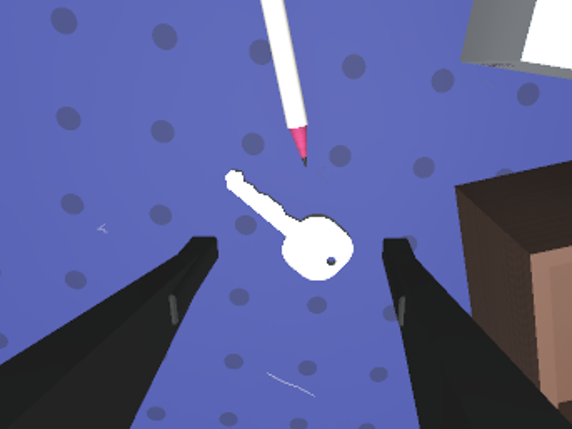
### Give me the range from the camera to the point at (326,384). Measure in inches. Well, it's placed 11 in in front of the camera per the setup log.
Depth: 11 in.

